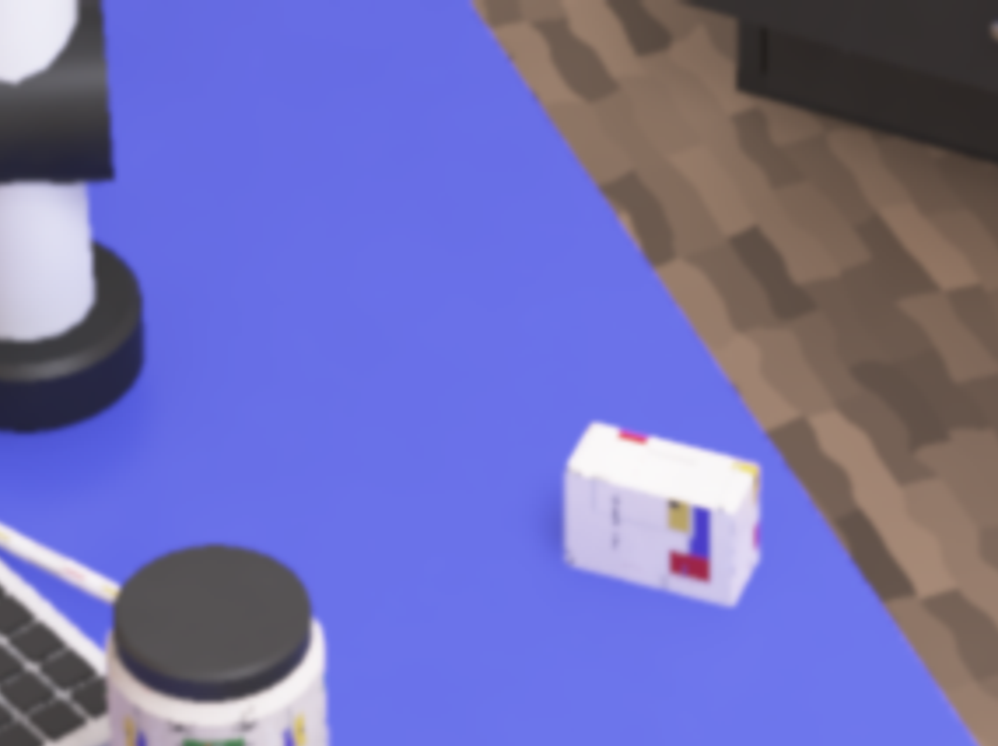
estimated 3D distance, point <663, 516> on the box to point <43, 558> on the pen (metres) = 0.24
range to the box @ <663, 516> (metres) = 3.01
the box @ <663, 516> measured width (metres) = 0.07
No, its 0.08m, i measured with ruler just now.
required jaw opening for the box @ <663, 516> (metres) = 0.08
